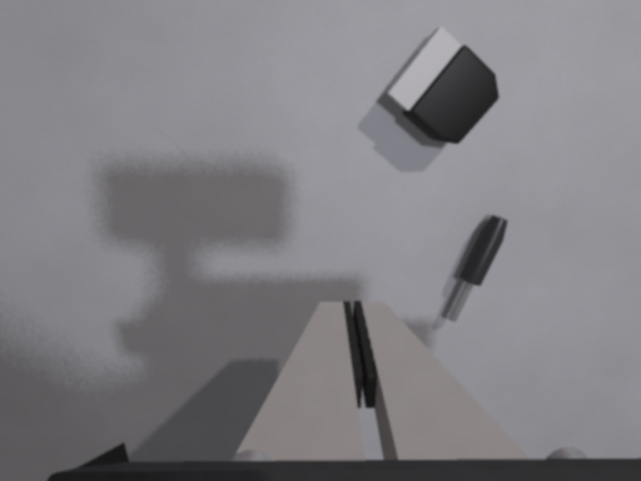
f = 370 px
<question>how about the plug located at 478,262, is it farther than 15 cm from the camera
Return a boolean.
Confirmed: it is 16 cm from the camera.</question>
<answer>True</answer>
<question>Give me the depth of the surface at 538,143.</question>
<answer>15.3 cm</answer>
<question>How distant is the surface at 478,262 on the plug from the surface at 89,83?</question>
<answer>17.3 cm</answer>
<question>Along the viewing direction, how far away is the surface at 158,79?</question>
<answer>14.3 cm</answer>
